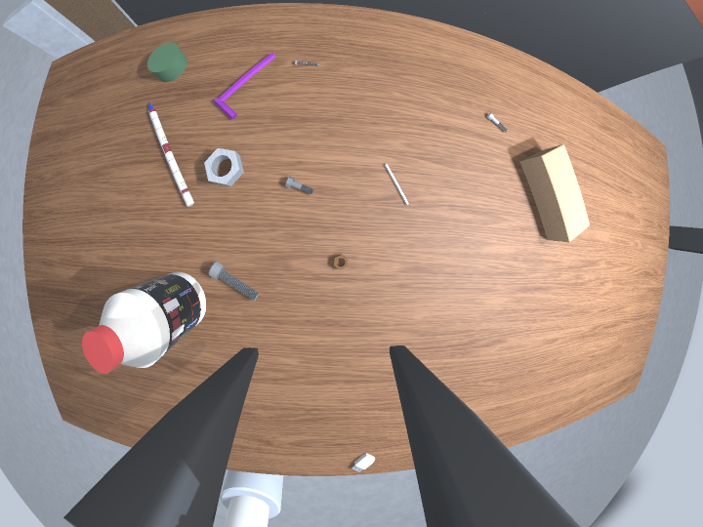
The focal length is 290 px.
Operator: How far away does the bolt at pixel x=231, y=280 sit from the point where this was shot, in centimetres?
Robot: It's roughly 25.4 cm from the lens.
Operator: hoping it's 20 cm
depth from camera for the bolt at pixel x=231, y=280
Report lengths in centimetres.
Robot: It's 25.4 cm away.
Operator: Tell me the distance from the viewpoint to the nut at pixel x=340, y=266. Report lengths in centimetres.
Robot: The camera is 26.9 cm from the nut at pixel x=340, y=266.
